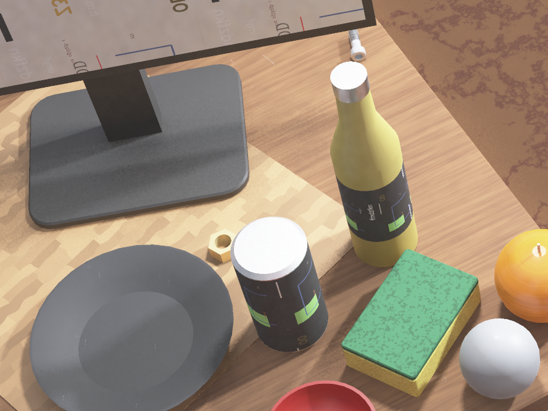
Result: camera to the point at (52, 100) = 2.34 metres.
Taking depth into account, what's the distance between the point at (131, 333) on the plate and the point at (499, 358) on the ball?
0.49 metres
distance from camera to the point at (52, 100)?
2.34 metres
